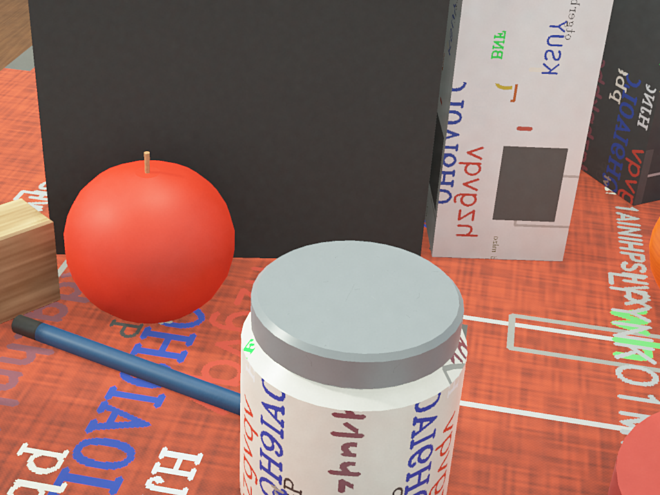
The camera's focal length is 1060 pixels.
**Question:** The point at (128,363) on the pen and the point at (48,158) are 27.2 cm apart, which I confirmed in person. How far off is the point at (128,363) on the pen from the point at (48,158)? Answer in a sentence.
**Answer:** A straight line from the point at (128,363) on the pen to the point at (48,158) would be 27.2 cm long.

